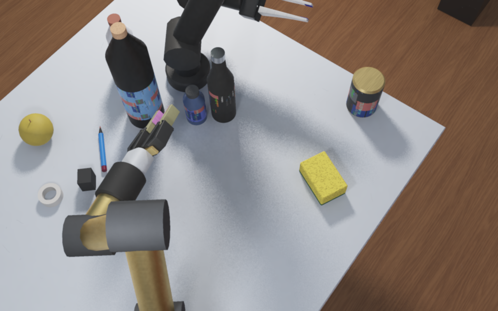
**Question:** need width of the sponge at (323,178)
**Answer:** about 0.07 meters

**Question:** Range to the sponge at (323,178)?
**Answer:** about 1.22 meters

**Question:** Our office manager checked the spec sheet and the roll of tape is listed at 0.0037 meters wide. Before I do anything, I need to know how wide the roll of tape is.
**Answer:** Roughly 0.06 meters. The 0.0037 meters figure must have the wrong number or unit.

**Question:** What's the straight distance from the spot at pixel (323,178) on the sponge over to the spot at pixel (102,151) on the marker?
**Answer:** about 0.51 meters

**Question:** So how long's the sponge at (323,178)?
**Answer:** about 0.1 meters

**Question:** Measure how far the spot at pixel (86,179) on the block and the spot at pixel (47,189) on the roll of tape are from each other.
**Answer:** about 0.1 meters

